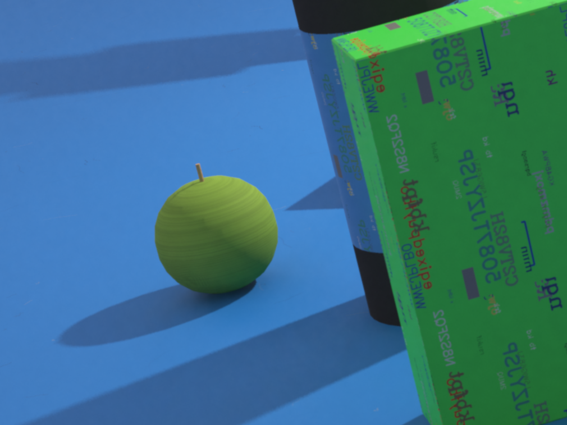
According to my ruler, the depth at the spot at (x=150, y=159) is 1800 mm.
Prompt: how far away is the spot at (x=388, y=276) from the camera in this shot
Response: Roughly 1298 mm.

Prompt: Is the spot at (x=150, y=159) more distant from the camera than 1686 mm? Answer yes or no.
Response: Yes.

